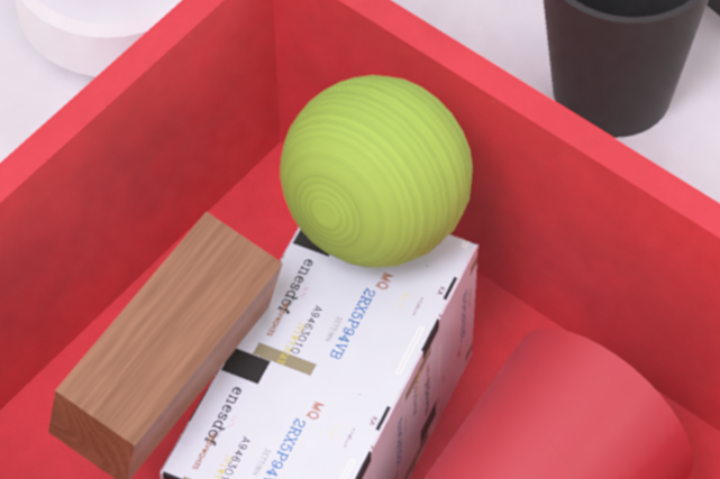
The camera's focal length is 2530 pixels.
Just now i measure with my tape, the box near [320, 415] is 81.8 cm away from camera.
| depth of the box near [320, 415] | 81.8 cm. |
